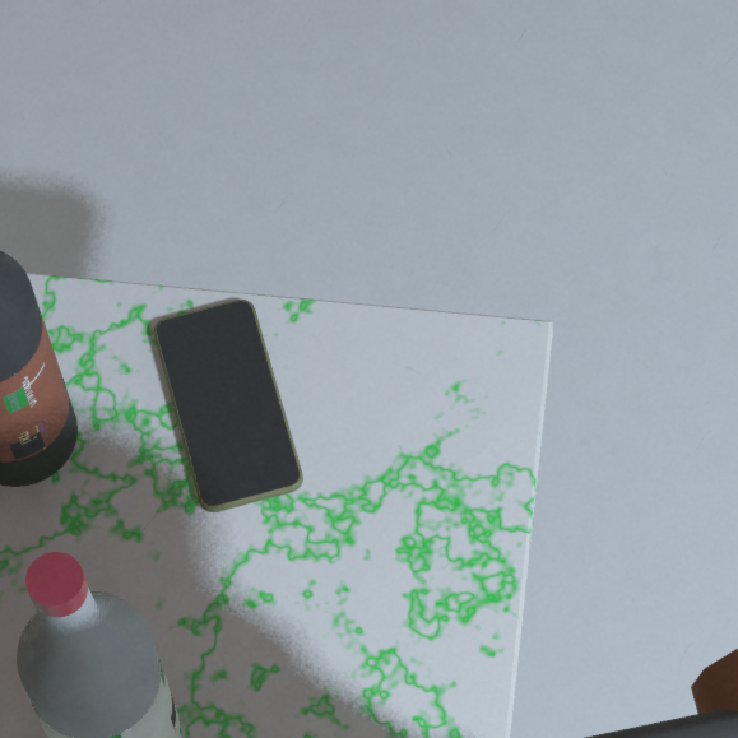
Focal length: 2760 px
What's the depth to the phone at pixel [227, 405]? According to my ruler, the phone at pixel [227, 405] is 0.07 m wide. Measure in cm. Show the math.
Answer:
True span = 7.0 cm (given)
Endpoints: (178, 419), (279, 391)
Apparent span = √((279 − 178)² + (419 − 391)²) = 105 px
Depth = focal length × true span / apparent span = 2760 × 7.0 / 105 = 184.0 cm
